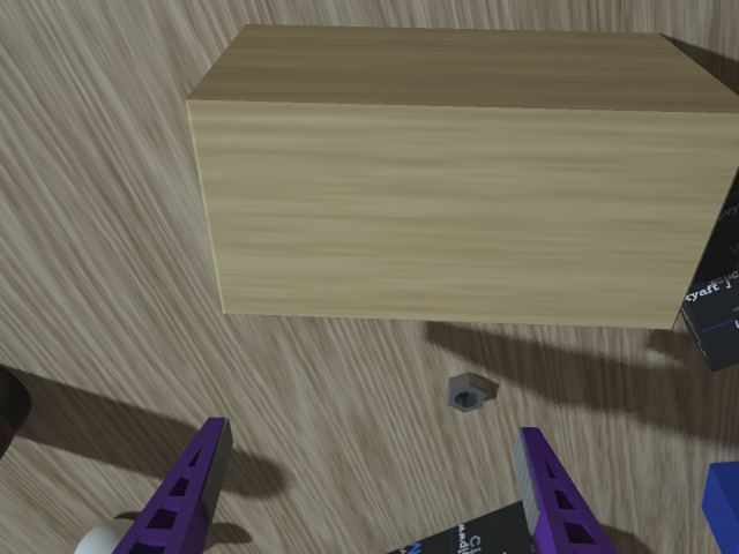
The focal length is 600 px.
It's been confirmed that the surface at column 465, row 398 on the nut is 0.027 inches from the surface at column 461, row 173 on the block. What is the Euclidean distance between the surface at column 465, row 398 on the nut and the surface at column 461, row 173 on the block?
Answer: About 5.1 inches, going by the photo. Is 0.027 inches a typo?
